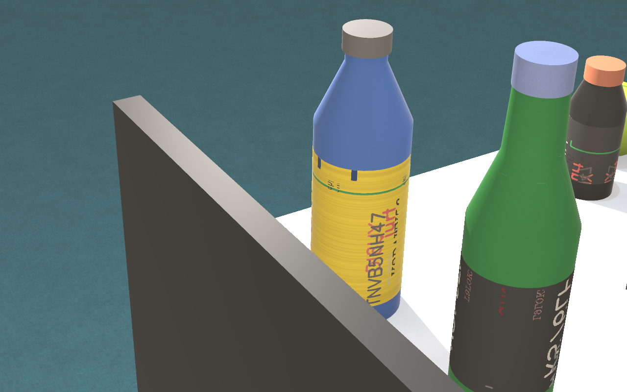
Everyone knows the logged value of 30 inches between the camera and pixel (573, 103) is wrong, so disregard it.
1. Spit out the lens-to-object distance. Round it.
32 inches
